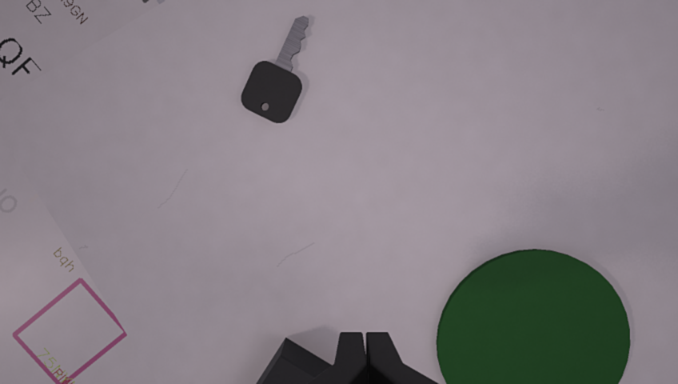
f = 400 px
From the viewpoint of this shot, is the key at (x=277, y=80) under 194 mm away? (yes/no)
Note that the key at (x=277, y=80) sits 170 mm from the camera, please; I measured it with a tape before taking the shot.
yes
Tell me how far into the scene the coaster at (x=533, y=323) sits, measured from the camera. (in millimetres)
179 mm
